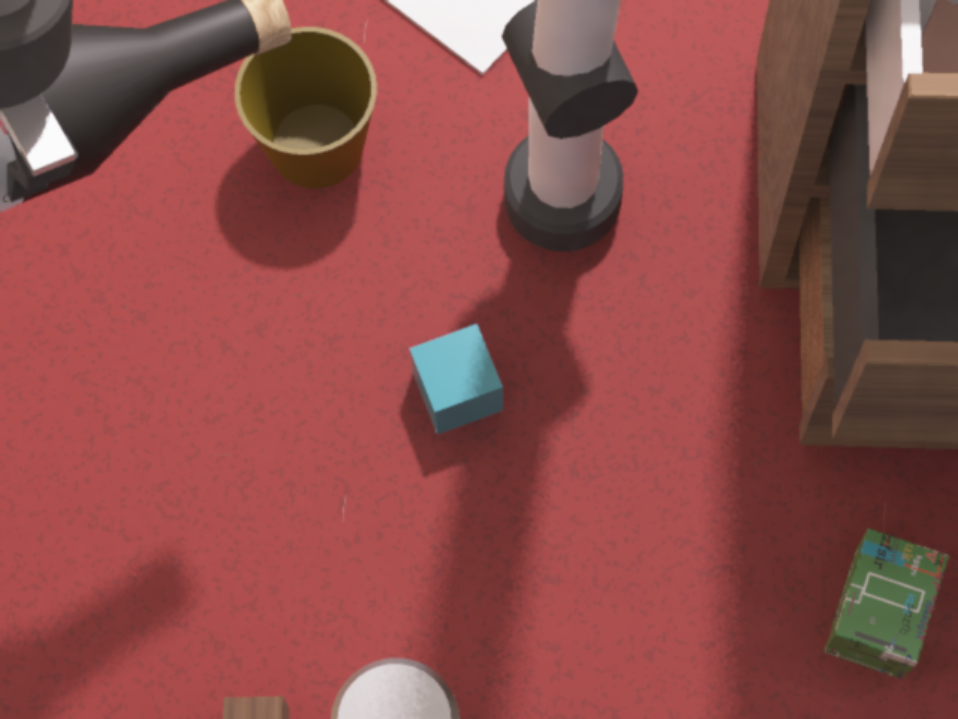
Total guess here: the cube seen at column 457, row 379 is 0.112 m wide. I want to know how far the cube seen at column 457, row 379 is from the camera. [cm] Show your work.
Actual size ≈ 4.4 cm
Opposite edges: (421, 392), (493, 365)
Apparent size = √((493 − 421)² + (392 − 365)²) = 77 px
Focal length ≈ 2150 px
Depth = focal length × actual size / apparent size = 2150 × 4.4 / 77 = 122.9 cm
